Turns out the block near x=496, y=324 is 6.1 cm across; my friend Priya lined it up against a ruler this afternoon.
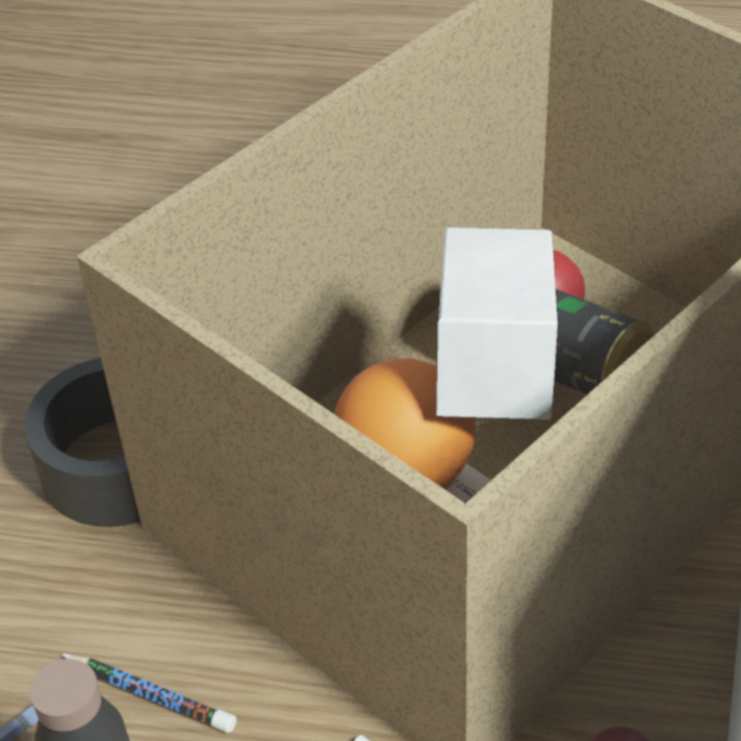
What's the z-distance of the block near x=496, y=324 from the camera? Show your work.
Real size ~ 6.1 cm (from the question)
Edge pixels: (440, 321), (556, 325)
Apparent size = sqrt((556 - 440)**2 + (325 - 321)**2) = 116 px
Focal length ~ 1530 px
Depth = focal length * real size / apparent size = 1530 * 6.1 / 116 = 80.5 cm
